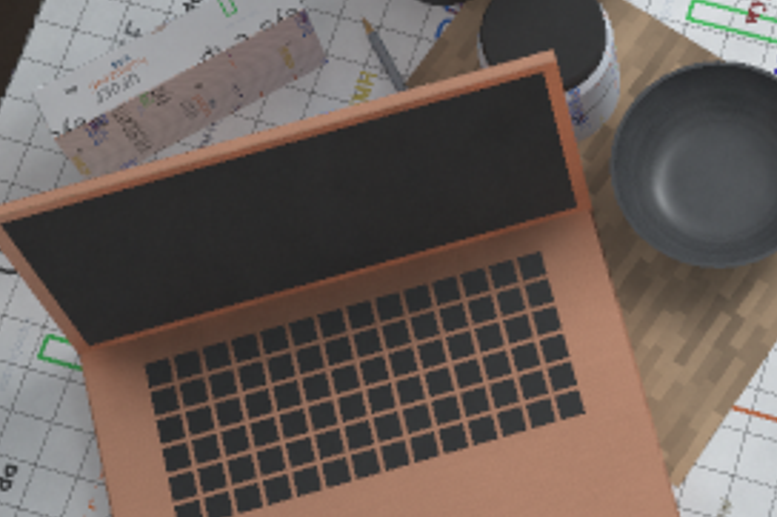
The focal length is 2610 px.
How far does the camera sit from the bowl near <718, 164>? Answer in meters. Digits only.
1.72
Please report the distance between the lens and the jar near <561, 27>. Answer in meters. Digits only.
1.65
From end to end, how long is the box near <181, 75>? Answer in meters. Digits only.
0.18
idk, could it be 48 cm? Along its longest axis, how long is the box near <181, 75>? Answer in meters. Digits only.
0.18
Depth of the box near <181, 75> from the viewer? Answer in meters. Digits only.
1.66
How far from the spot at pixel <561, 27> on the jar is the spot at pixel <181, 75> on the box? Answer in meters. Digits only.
0.24
